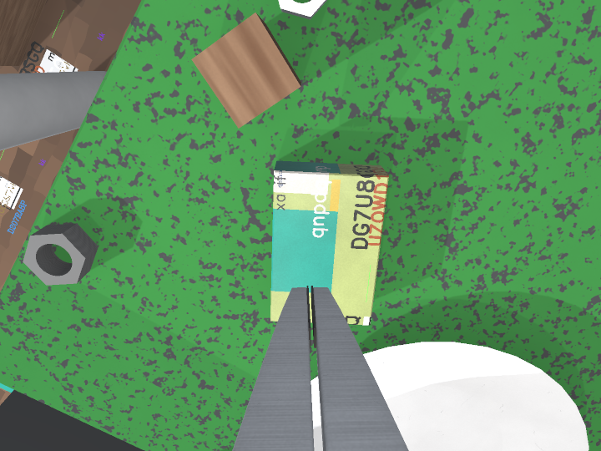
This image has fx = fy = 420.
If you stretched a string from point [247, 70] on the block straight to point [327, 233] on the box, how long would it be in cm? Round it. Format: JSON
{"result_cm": 9}
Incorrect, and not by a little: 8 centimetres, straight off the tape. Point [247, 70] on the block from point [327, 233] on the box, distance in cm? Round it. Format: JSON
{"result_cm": 8}
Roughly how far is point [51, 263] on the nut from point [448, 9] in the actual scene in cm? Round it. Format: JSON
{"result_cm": 23}
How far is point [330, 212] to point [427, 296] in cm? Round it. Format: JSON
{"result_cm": 8}
